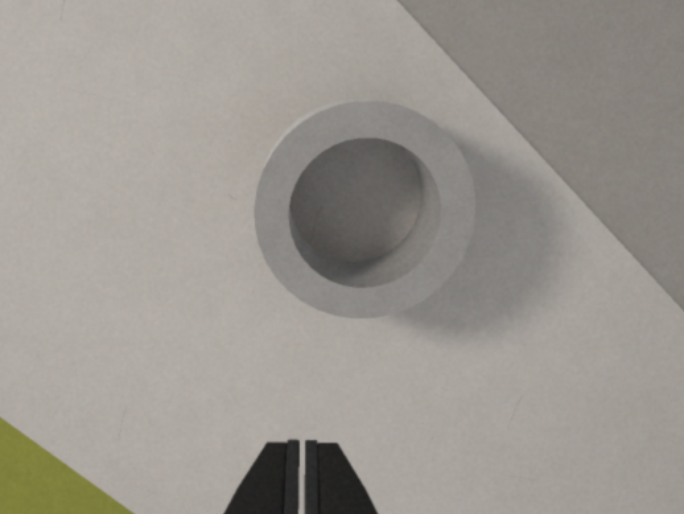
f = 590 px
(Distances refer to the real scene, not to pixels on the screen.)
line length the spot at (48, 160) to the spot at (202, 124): 0.089m
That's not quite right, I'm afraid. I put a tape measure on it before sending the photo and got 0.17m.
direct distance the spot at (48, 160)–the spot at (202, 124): 0.17m
